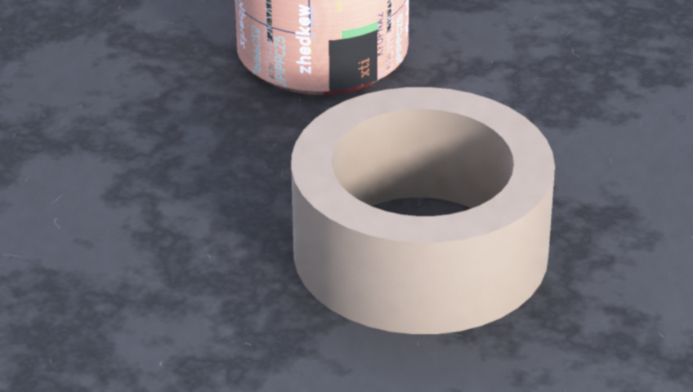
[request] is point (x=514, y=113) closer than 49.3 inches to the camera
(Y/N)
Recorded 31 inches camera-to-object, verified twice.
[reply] Y
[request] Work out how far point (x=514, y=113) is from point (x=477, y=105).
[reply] 0.6 inches
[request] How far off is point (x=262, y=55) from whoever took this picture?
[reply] 34.3 inches.
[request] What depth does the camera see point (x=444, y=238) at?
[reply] 28.5 inches.
